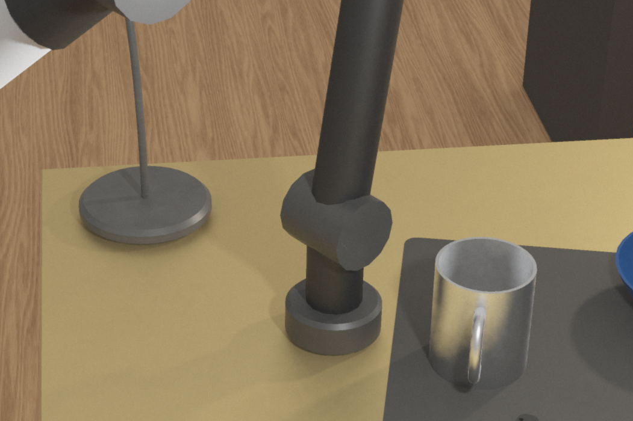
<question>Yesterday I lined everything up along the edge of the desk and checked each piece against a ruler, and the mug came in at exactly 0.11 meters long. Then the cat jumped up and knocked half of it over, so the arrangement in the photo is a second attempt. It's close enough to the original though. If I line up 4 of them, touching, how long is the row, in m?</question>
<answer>0.44</answer>
